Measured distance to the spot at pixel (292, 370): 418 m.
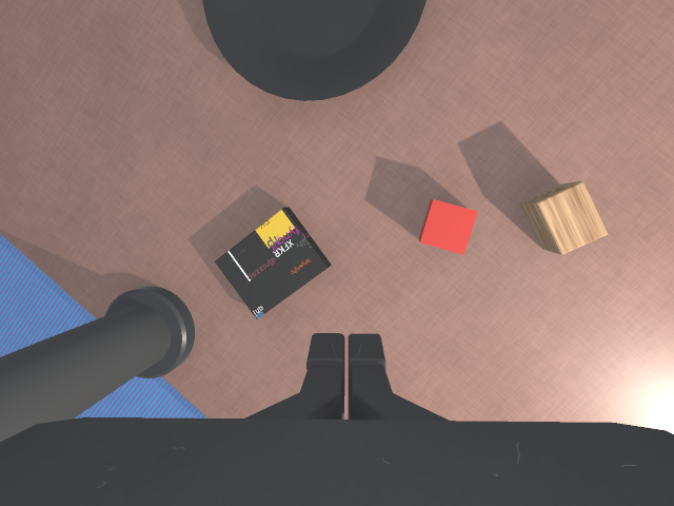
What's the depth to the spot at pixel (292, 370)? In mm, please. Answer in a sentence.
It looks closer to 418 mm, so I'd double-check that 418 m.
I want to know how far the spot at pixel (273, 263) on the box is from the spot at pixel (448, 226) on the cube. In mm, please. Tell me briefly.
Approximately 156 mm.
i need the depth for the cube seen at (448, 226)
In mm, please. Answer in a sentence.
I'd estimate 345 mm.
